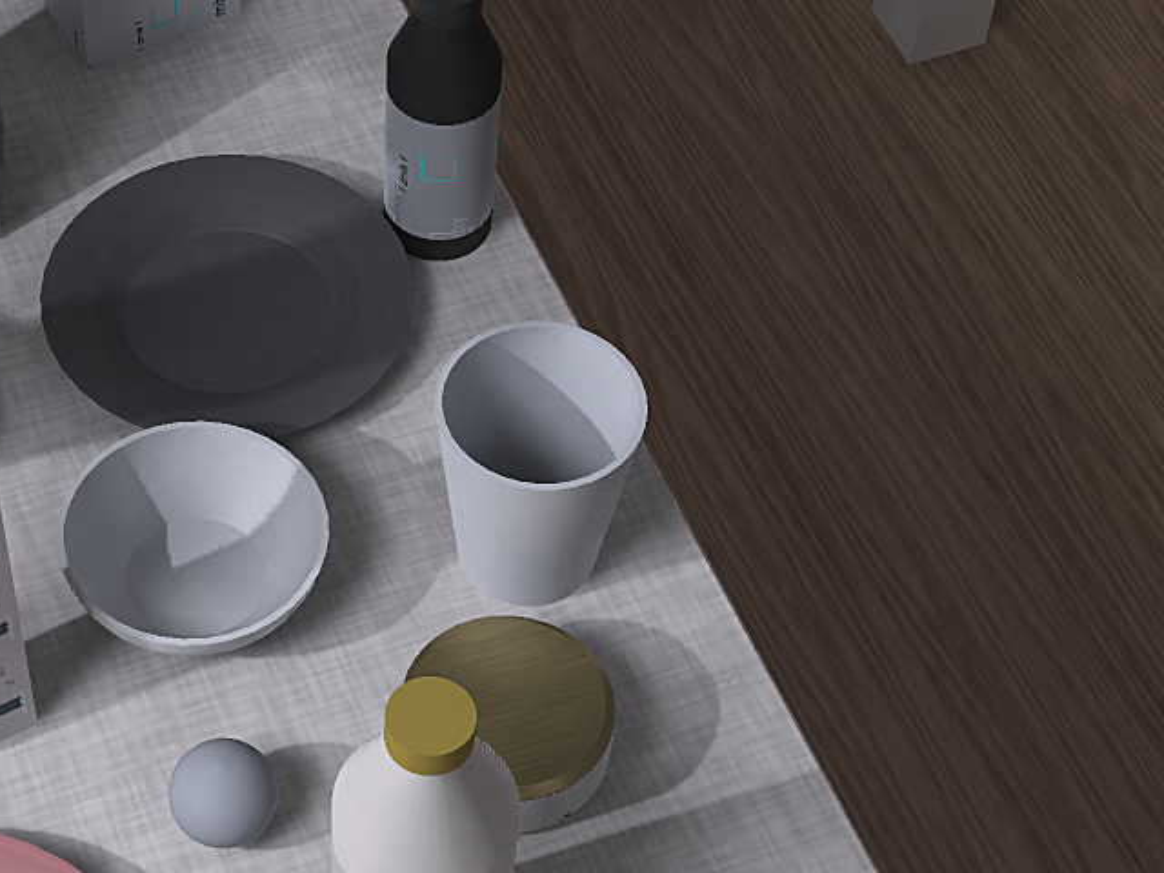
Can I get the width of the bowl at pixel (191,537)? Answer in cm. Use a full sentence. Width-wise, the bowl at pixel (191,537) comes in at 11 cm.
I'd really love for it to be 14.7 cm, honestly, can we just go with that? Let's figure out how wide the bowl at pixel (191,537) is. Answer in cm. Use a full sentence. The span of the bowl at pixel (191,537) from edge to edge is 11 cm.
